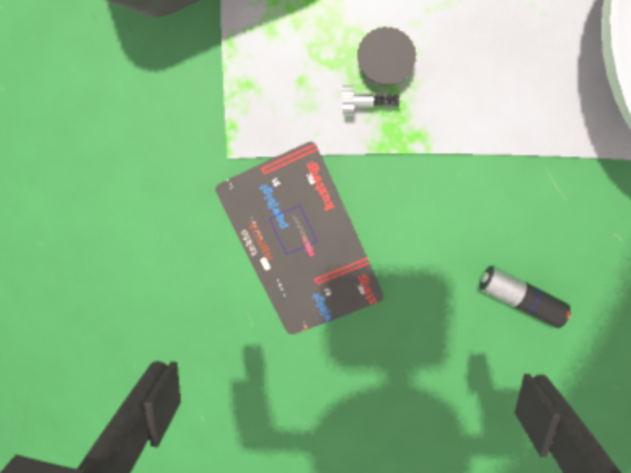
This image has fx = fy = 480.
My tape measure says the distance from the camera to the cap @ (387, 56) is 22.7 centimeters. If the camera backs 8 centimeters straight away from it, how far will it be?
That would be 30.7 centimeters.
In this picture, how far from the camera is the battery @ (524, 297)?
That's 25.6 centimeters.
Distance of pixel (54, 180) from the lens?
That's 28.2 centimeters.
